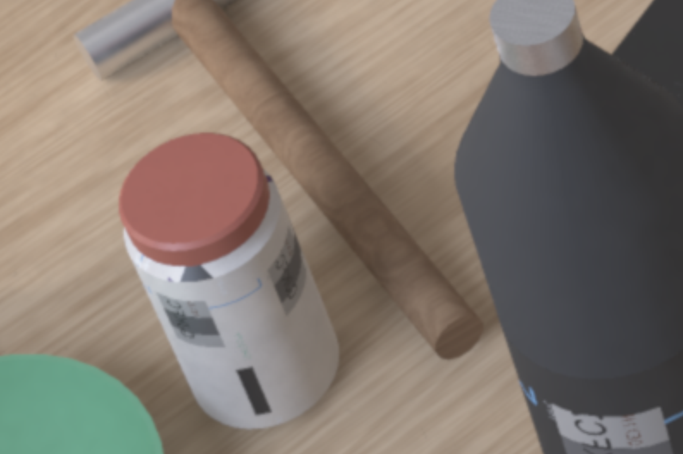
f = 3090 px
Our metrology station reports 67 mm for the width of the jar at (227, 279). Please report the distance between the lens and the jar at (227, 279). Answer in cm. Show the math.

True size ≈ 6.7 cm (your figure)
Opposite edges: (157, 311), (301, 249)
Apparent size = sqrt((301 - 157)^2 + (311 - 249)^2) = 157 px
Depth = focal length * true size / apparent size = 3090 * 6.7 / 157 = 131.9 cm
